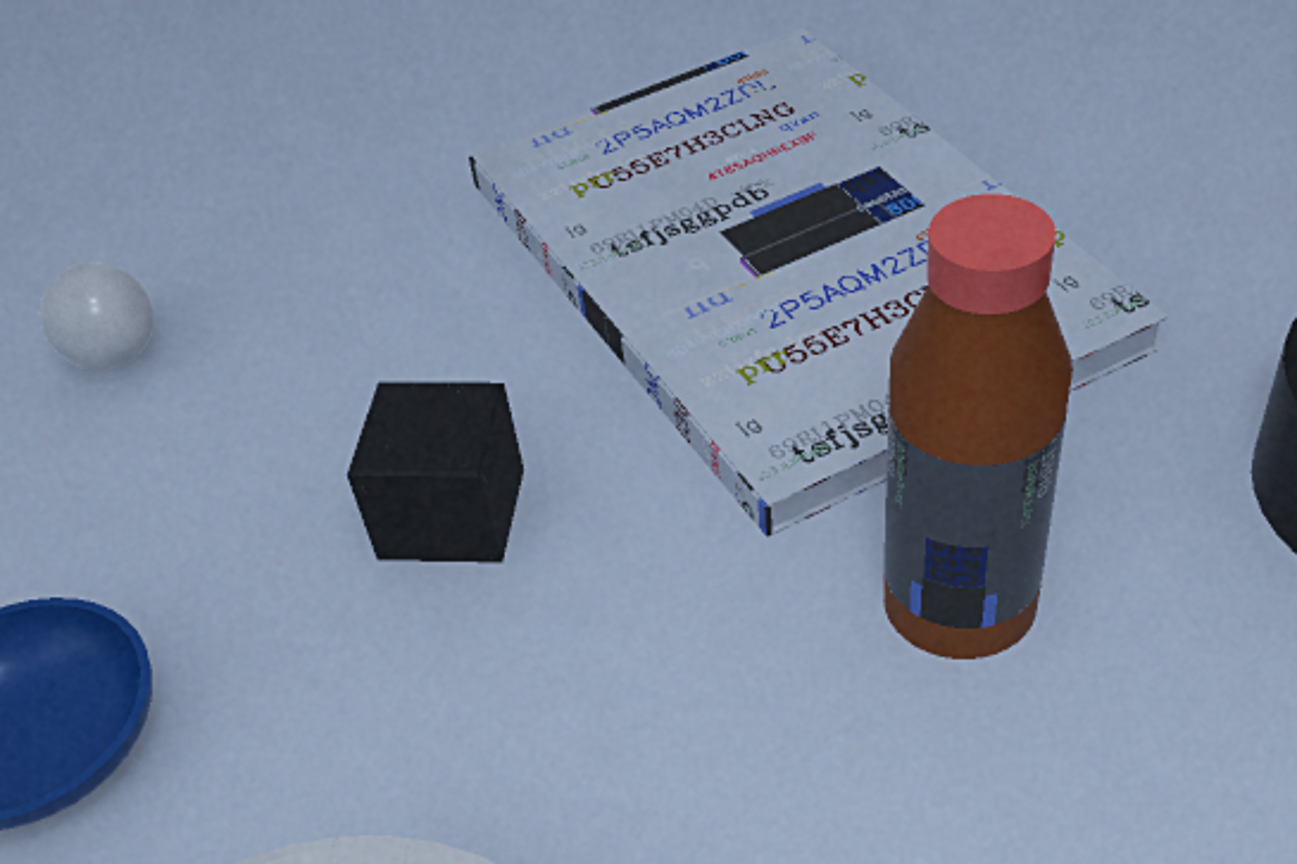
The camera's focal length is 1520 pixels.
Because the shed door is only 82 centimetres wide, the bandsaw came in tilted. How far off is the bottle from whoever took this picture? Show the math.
Physical size ≈ 4.4 cm
Edge pixels: (889, 421), (1063, 431)
Size in pixels = √((1063 - 889)² + (431 - 421)²) = 174 px
Distance = focal length × physical size / size in pixels = 1520 × 4.4 / 174 = 38.4 cm
